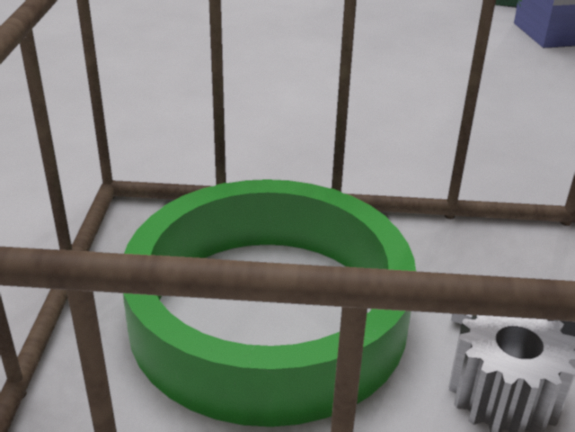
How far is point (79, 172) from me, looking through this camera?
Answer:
Along the camera's viewing axis, point (79, 172) is 12.7 inches out.
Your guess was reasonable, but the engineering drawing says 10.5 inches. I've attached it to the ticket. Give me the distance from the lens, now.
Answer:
Seen from the camera, point (79, 172) lies at a depth of 10.5 inches.
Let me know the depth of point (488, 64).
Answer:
Seen from the camera, point (488, 64) lies at a depth of 13.8 inches.
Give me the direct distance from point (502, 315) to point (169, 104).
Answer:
The distance from point (502, 315) to point (169, 104) is 9.1 inches.
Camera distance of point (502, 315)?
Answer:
Measured from the camera, point (502, 315) is 3.9 inches away.
